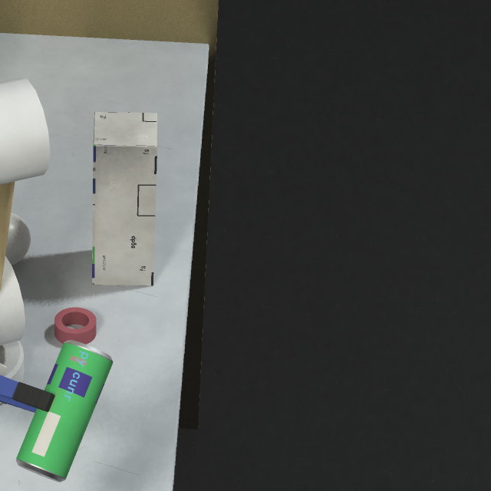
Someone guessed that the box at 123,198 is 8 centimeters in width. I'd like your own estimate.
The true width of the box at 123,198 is 7 centimeters.
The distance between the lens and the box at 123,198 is 262 centimeters.
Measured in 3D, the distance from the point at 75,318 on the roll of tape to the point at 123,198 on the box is 15 centimeters.
